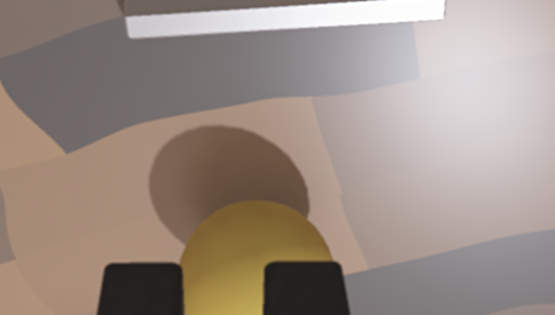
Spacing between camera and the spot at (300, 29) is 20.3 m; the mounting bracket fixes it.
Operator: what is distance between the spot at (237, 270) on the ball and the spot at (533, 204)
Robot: About 8.6 cm apart.
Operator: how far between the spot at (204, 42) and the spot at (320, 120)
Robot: Just about 3.6 cm.
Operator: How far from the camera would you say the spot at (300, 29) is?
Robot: That 20.3 m doesn't fit this picture. I'd estimate 20.3 cm.
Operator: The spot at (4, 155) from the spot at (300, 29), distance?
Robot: I get 8.3 cm.
